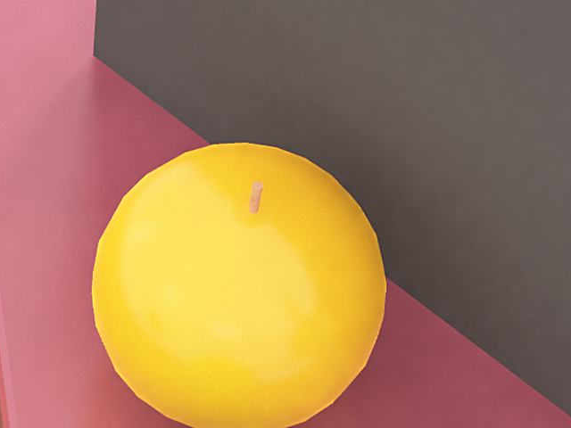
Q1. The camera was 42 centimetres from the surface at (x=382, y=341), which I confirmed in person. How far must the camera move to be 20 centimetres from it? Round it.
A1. 22 centimetres

